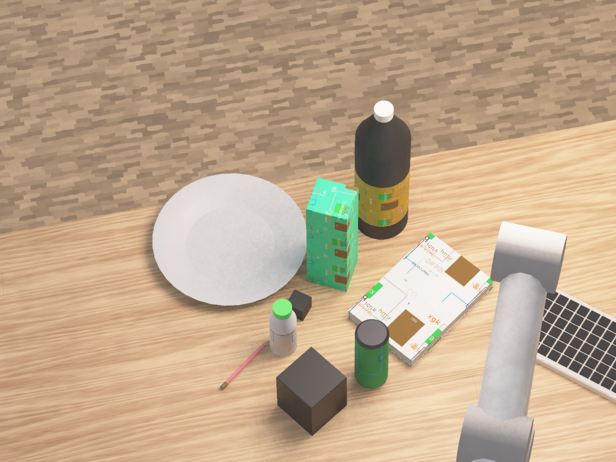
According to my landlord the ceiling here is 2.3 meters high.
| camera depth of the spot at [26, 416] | 4.06 meters. |
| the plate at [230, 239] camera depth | 4.22 meters. |
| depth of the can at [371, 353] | 3.98 meters. |
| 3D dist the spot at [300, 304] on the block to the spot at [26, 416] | 0.47 meters. |
